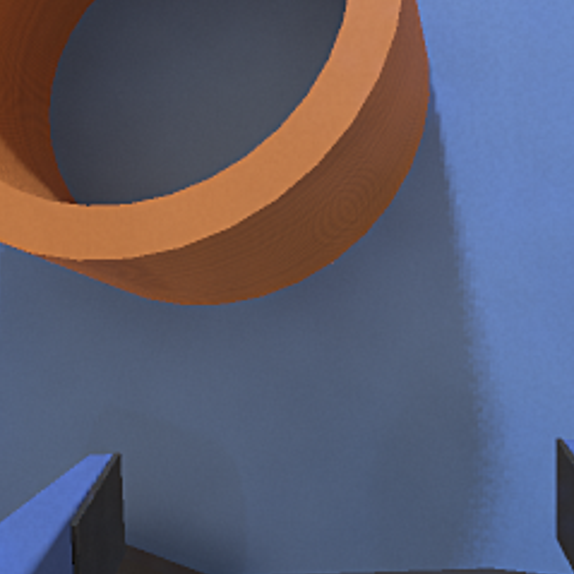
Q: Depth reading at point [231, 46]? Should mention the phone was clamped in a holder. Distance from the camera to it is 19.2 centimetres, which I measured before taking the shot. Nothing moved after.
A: 19.2 centimetres.
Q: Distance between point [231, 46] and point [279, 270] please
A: 5.6 centimetres.
